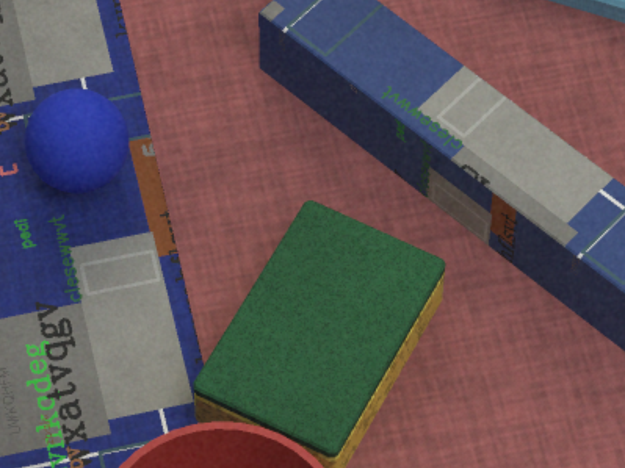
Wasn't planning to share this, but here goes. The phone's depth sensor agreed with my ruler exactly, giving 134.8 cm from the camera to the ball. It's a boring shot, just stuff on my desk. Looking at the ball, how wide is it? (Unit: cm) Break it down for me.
Depth = 134.8 cm (your figure)
Edge pixels: (25, 140), (127, 140)
Apparent size = 127 - 25 = 102 px
Focal length: about 2810 px
Real size = depth * apparent size / focal length = 134.8 * 102 / 2810 = 4.9 cm
